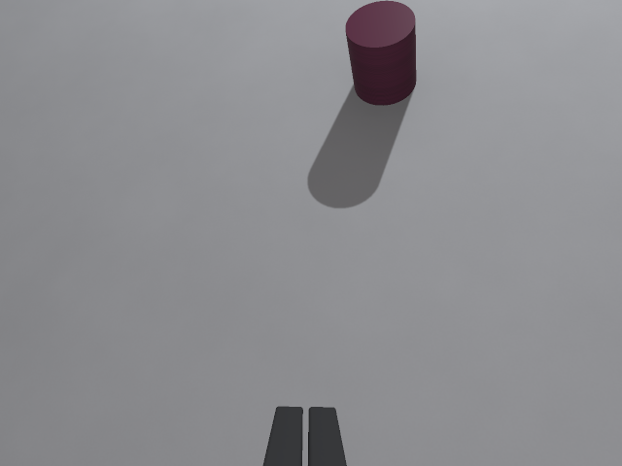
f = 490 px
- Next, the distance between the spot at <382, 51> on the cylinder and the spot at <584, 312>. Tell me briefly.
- Roughly 0.14 metres in a straight line.
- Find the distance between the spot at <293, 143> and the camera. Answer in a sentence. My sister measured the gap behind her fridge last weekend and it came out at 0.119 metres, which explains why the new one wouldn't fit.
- That's 0.256 metres.
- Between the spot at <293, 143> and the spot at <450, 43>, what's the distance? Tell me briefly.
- About 0.104 metres.
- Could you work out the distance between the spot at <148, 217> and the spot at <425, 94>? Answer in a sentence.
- My estimate is 0.156 metres.
